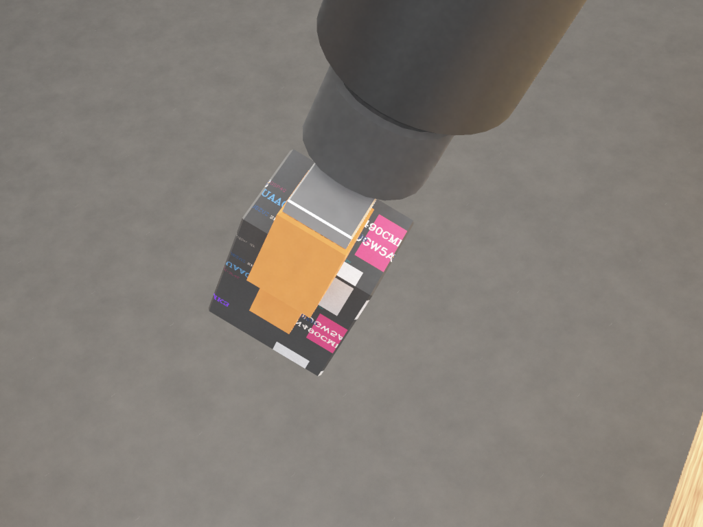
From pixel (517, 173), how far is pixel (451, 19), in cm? 170.9
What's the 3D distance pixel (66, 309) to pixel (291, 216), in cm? 149.4
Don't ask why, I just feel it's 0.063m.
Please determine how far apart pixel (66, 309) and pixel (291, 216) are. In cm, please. 149.4
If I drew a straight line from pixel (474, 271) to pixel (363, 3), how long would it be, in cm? 151.3
